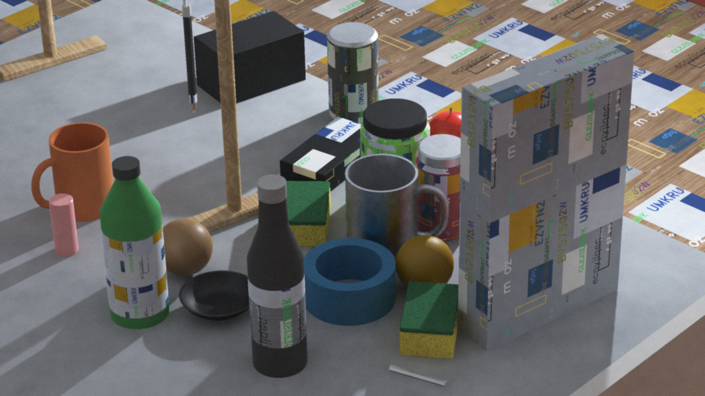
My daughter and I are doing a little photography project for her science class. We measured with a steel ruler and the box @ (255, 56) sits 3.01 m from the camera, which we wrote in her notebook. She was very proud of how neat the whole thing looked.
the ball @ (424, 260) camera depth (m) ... 2.54
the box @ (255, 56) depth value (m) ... 3.01
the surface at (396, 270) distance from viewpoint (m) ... 2.63
